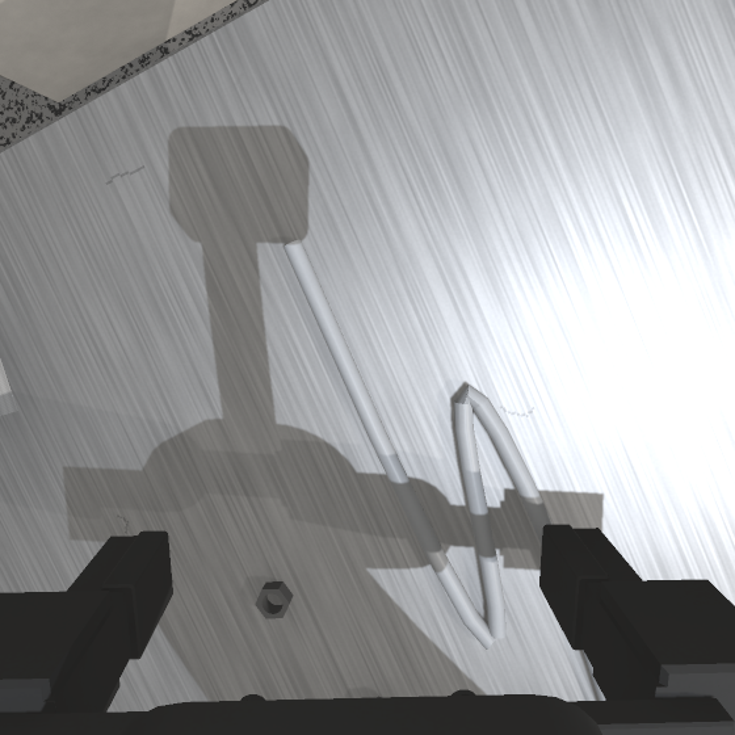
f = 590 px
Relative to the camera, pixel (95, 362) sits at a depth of 185 mm.
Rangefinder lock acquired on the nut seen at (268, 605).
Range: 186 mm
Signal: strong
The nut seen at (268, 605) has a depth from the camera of 186 mm.
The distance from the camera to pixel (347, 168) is 167 mm.
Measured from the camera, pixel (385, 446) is 171 mm away.
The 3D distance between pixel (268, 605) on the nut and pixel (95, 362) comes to 94 mm.
